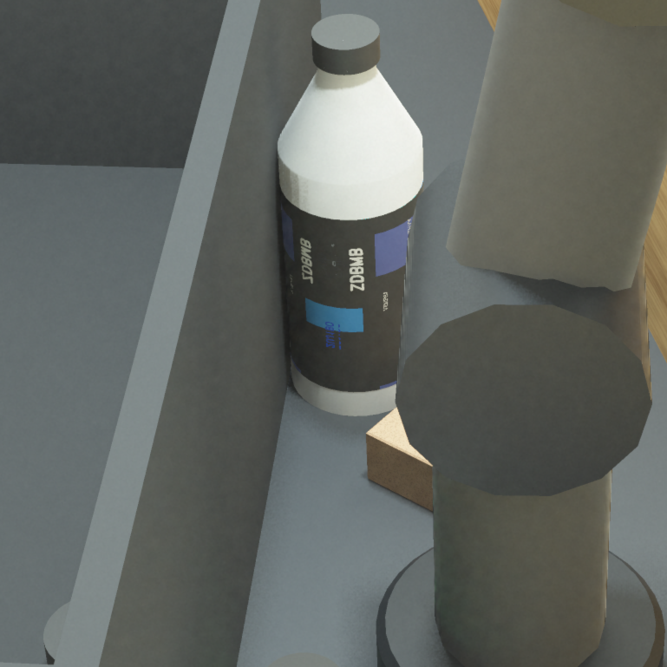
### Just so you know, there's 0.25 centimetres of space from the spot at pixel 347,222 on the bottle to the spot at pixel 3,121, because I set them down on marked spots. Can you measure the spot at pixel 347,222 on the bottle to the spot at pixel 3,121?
That 0.25 centimetres doesn't fit this picture. I'd estimate 30 centimetres.

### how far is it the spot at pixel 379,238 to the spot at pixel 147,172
approx. 25.9 centimetres

